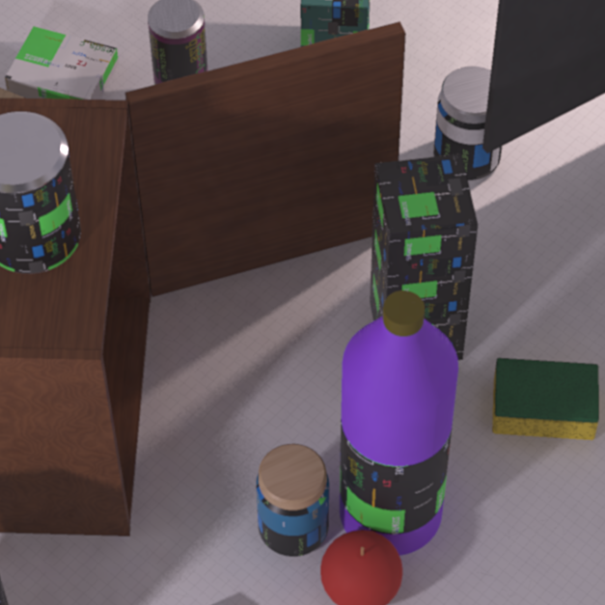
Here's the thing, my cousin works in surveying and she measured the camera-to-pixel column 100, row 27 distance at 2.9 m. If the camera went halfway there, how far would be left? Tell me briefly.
That would be 1.45 m.
